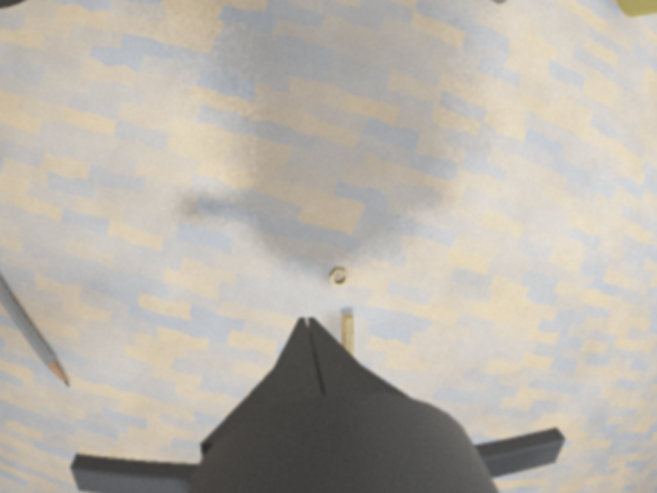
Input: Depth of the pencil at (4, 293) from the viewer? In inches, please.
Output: 8.7
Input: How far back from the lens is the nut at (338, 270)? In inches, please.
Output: 9.9
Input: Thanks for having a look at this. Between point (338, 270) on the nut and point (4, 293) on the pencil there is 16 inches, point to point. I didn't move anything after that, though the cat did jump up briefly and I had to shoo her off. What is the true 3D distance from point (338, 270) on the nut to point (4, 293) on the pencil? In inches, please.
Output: 16
